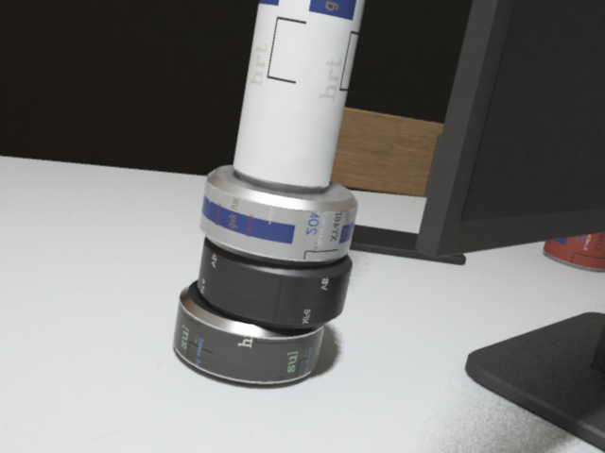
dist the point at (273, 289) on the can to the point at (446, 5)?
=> 344 centimetres.
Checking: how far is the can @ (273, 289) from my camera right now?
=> 35.4 centimetres.
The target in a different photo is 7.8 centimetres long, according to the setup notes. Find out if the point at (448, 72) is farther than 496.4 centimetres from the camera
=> Nope.
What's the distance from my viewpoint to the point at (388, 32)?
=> 349.7 centimetres.
